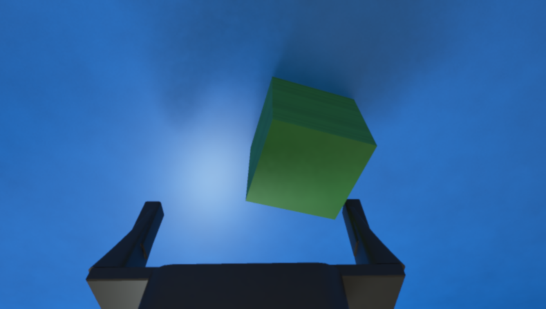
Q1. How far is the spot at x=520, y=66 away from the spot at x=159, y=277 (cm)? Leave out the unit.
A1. 19.7

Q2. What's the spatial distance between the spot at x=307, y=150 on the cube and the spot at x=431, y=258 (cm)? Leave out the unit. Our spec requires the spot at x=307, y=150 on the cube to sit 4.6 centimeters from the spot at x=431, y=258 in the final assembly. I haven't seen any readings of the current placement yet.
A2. 18.2

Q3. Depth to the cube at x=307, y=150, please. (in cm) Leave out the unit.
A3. 13.8

